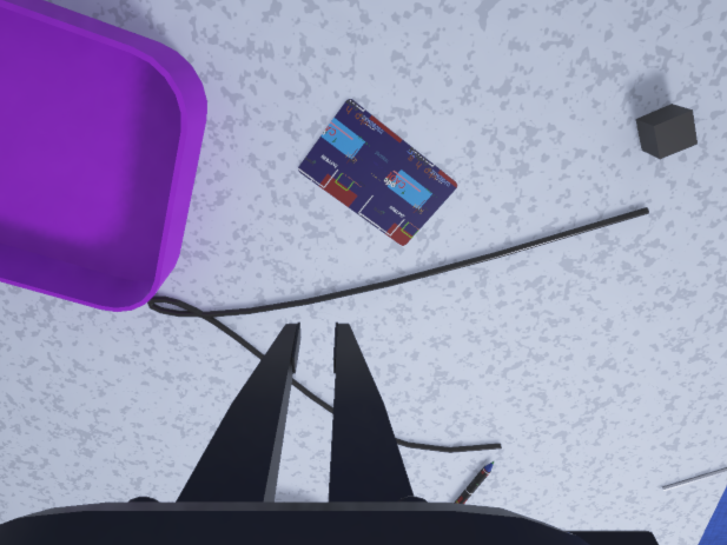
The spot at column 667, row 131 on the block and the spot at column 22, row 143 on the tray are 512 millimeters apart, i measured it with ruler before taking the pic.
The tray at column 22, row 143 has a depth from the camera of 399 millimeters.
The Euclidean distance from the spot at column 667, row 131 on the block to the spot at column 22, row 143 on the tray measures 512 millimeters.
